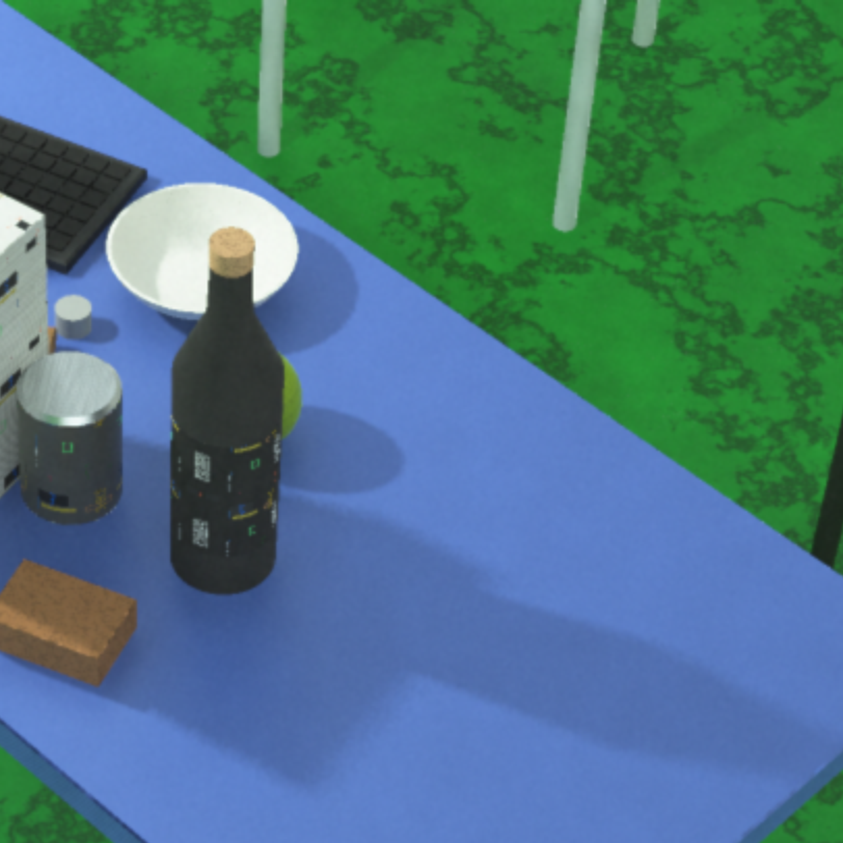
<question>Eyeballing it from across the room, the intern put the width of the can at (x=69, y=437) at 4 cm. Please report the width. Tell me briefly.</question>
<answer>It's about 7 cm across.</answer>
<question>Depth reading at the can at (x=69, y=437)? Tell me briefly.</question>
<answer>Looks like 219 cm.</answer>
